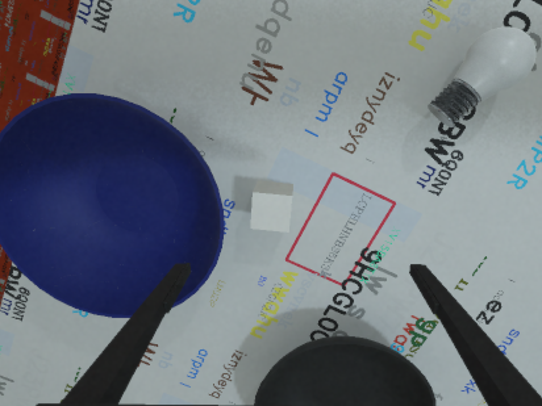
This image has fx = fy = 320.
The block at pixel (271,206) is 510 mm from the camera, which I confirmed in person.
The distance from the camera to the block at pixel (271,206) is 510 mm.
